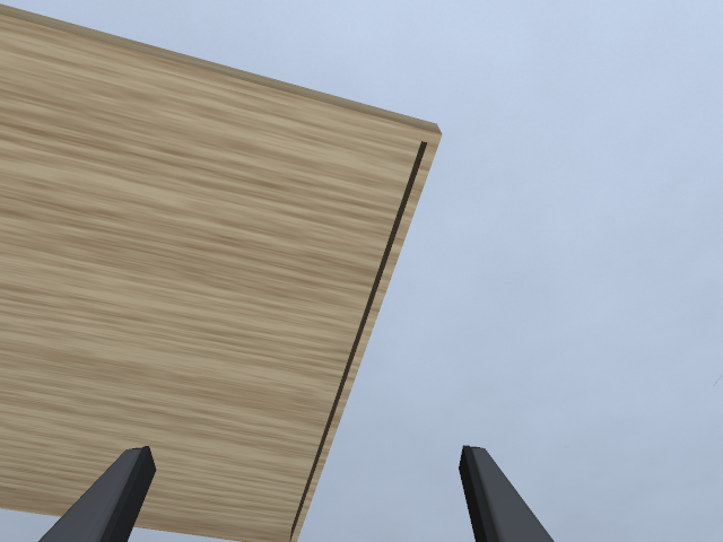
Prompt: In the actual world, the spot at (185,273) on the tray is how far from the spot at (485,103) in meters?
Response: about 0.132 m

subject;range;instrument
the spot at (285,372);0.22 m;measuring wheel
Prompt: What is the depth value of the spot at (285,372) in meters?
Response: 0.22 m

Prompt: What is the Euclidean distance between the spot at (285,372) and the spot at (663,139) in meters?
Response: about 0.177 m

